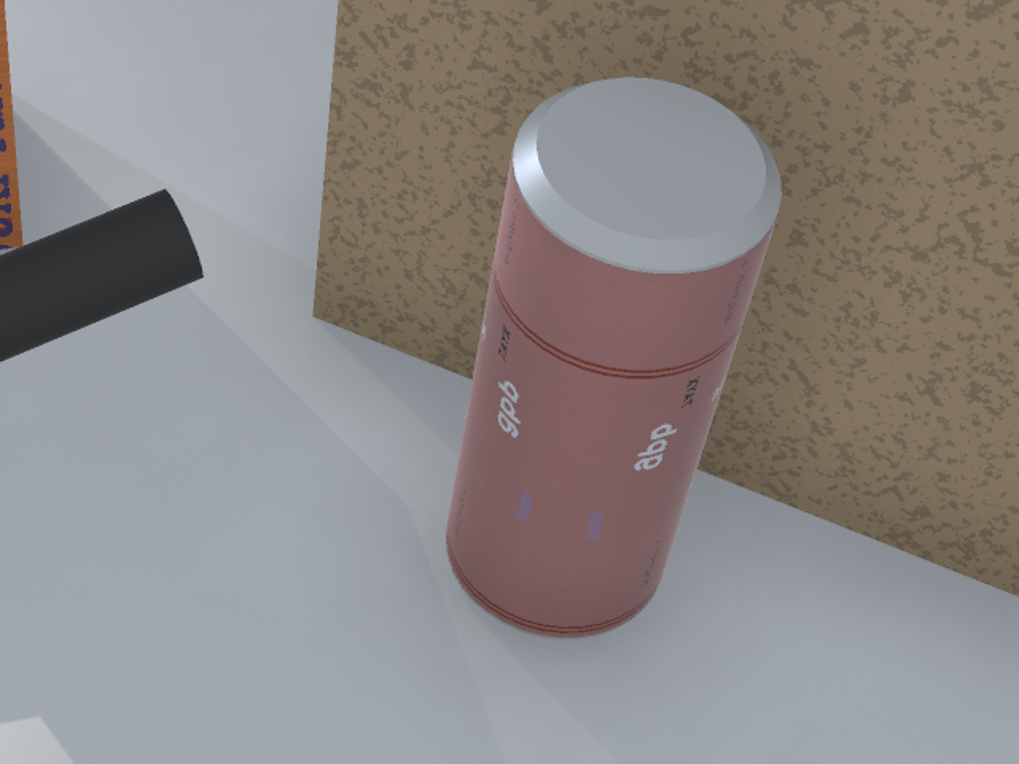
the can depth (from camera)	40 centimeters
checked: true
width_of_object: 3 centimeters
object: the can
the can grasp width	3 centimeters
